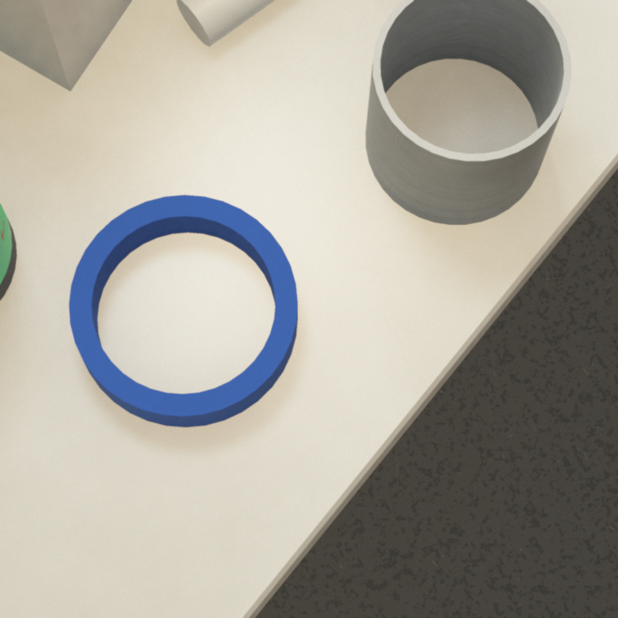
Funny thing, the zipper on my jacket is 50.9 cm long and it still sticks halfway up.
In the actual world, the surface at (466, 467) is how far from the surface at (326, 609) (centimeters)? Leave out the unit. 15.8
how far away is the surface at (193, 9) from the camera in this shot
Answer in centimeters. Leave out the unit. 80.3
